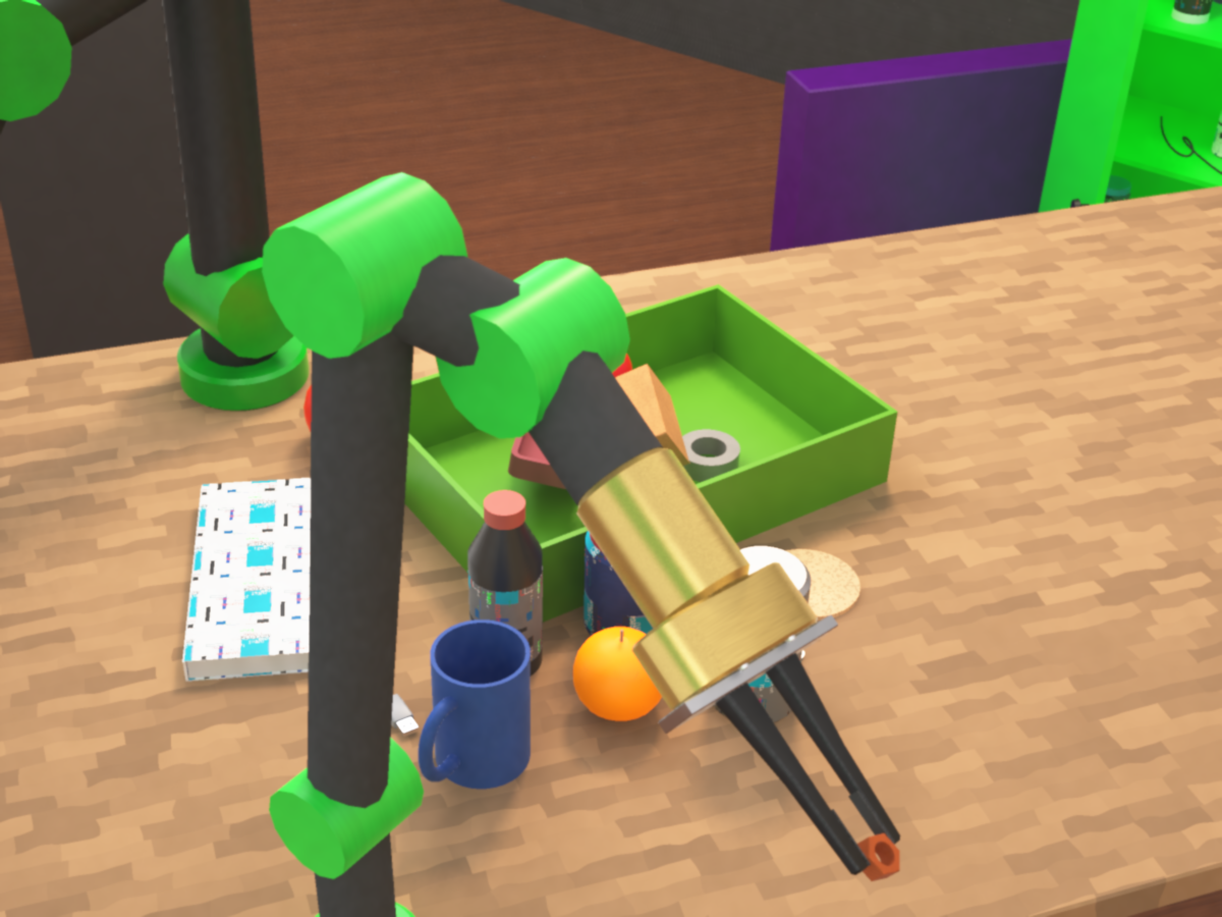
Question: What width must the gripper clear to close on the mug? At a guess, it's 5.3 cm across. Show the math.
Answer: Depth ≈ 111.6 cm
Opposite edges: (432, 698), (529, 710)
Span in pixels = √((529 - 432)² + (710 - 698)²) = 98 px
Focal length ≈ 1630 px
Real span = depth × span in pixels / focal length = 111.6 × 98 / 1630 = 6.7 cm
